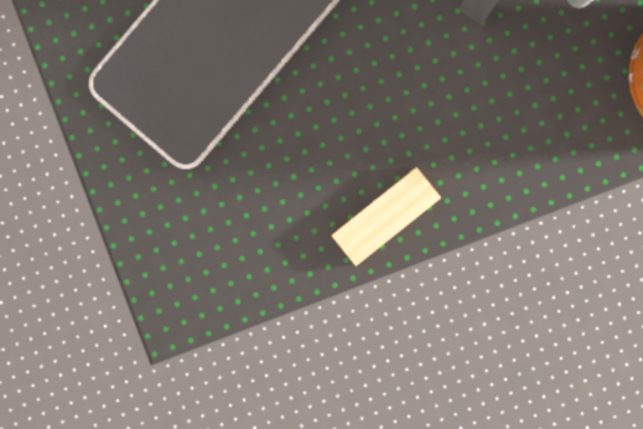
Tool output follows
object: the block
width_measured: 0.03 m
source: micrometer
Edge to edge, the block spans 0.03 m.
